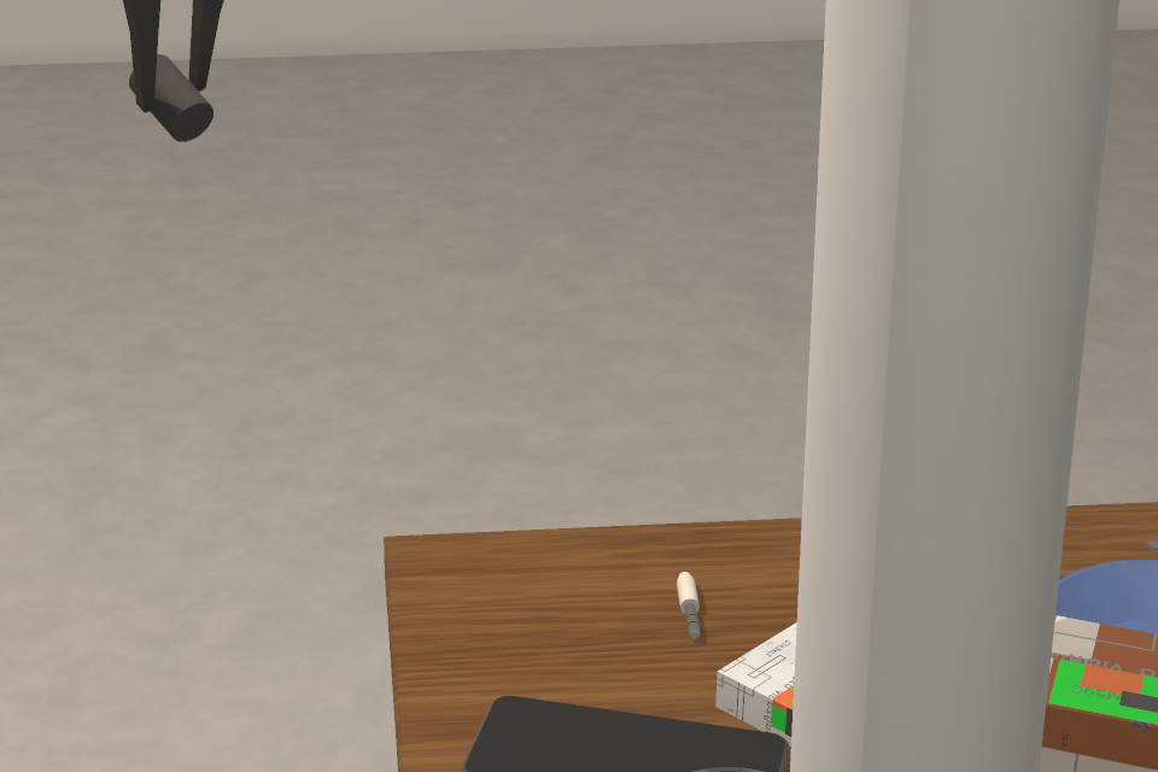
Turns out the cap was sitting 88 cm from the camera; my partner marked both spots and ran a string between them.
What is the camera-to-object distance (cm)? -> 88
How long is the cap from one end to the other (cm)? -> 2.8
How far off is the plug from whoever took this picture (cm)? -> 124
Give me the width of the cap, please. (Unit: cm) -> 1.9
